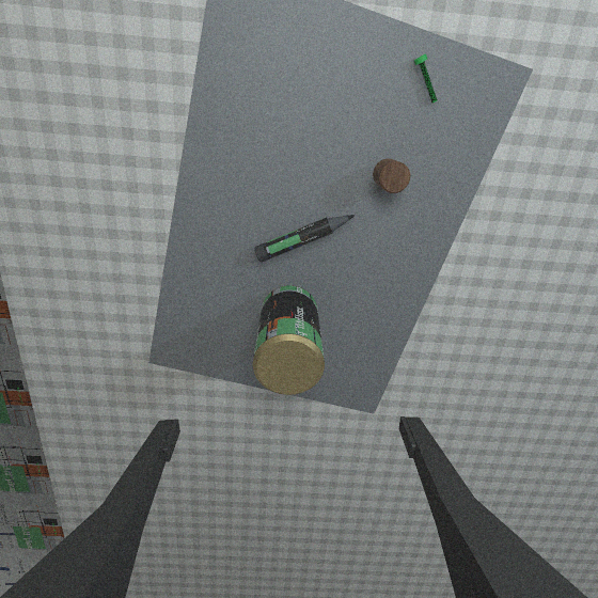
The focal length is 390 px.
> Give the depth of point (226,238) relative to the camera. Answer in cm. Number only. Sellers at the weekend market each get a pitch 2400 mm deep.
43.2
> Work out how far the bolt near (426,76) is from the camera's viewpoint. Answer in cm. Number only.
36.5
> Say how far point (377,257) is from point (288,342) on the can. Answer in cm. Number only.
16.2
